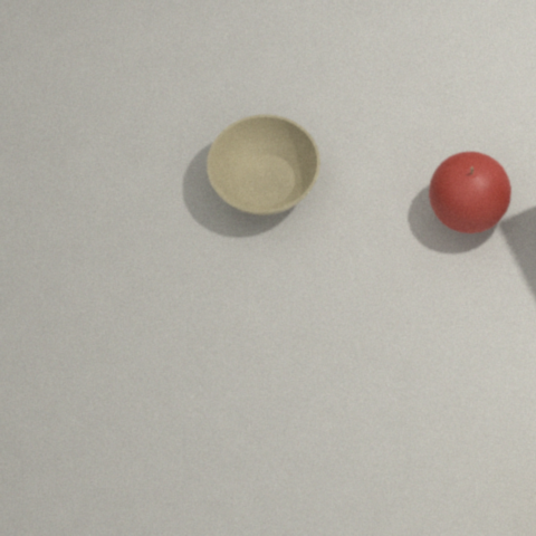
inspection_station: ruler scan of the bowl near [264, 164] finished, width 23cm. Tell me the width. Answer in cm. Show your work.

True size ≈ 23.0 cm (from the question)
So the width is 23.0 cm.
